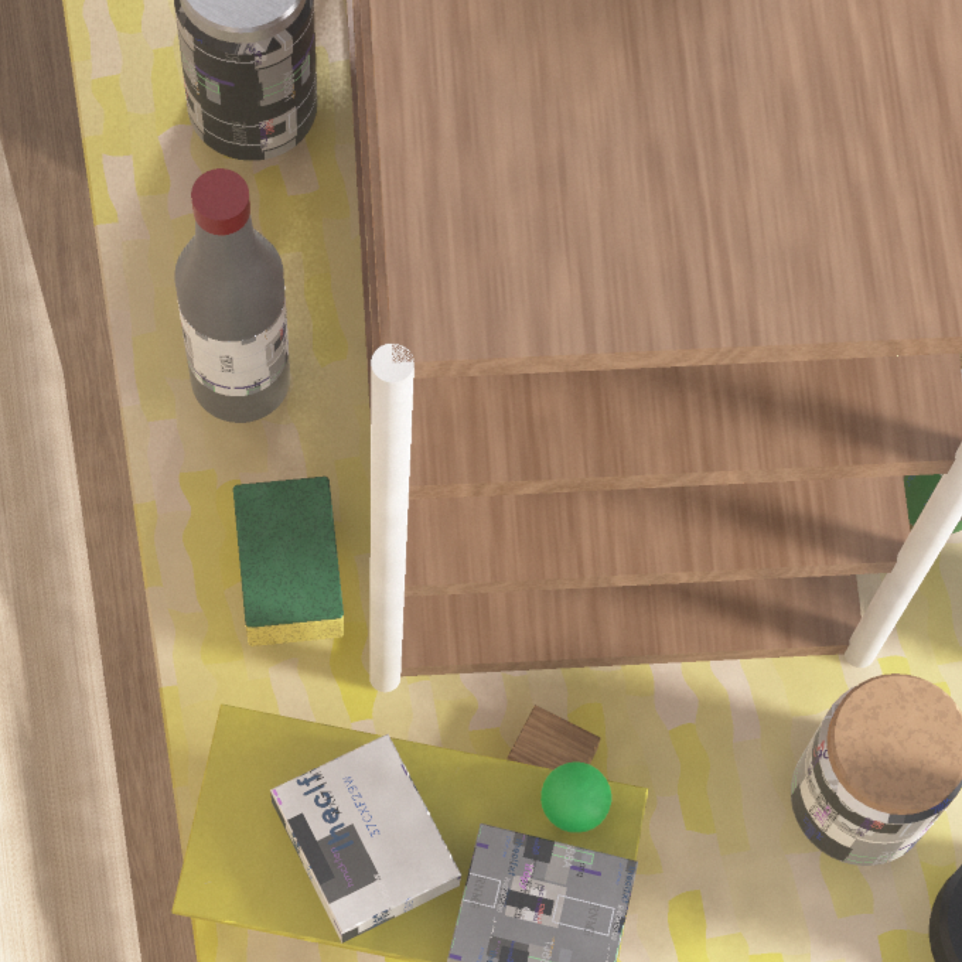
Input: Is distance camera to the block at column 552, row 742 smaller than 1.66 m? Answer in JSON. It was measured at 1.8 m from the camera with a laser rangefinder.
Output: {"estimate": false}
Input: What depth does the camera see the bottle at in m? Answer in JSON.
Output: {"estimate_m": 1.74}
